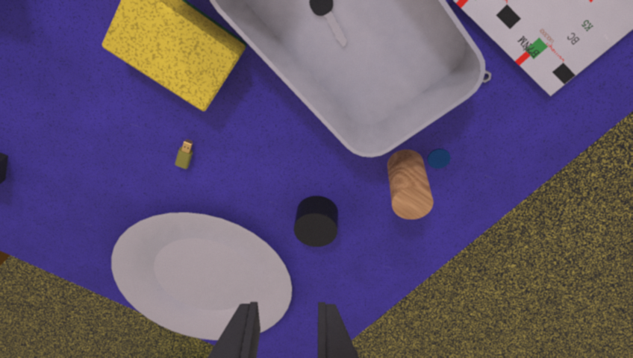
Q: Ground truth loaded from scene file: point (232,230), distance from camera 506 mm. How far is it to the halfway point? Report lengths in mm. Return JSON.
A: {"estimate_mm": 253}
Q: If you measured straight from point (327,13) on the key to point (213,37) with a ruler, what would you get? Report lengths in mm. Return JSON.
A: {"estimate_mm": 97}
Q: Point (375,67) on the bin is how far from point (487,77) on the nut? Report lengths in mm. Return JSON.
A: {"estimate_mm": 102}
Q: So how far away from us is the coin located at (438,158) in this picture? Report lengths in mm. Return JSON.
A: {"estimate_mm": 448}
